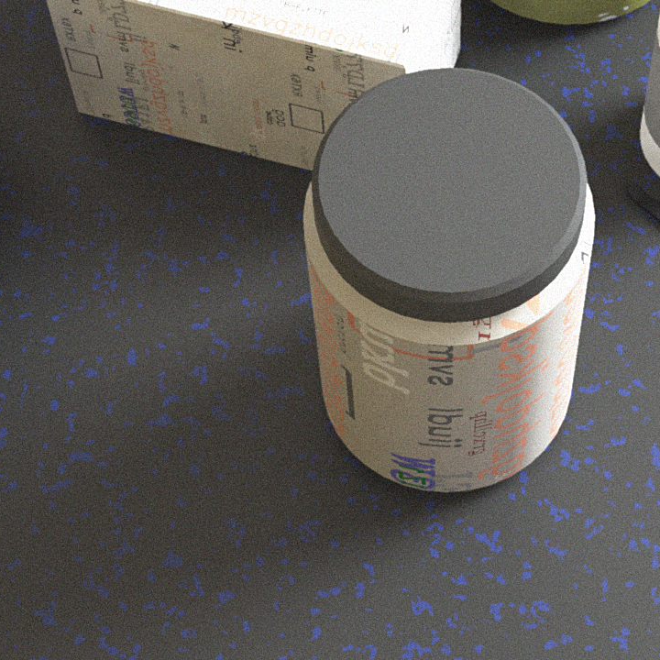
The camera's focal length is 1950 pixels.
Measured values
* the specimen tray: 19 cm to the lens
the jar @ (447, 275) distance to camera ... 50.2 cm
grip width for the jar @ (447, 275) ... 7.5 cm
